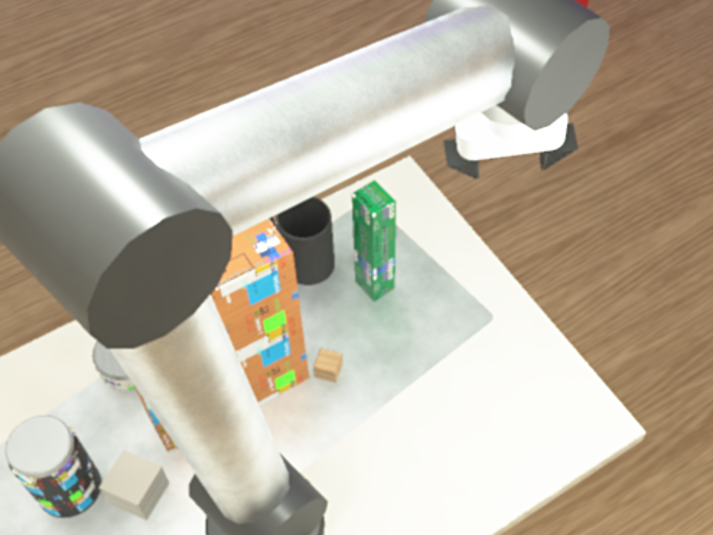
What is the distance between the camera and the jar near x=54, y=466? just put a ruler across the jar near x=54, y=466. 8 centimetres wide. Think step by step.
Physical size ~ 8.0 cm (as stated)
Opposite edges: (26, 489), (81, 443)
Apparent size = sqrt((81 - 26)**2 + (489 - 443)**2) = 72 px
Focal length ~ 980 px
Depth = focal length * physical size / apparent size = 980 * 8.0 / 72 = 108.9 cm
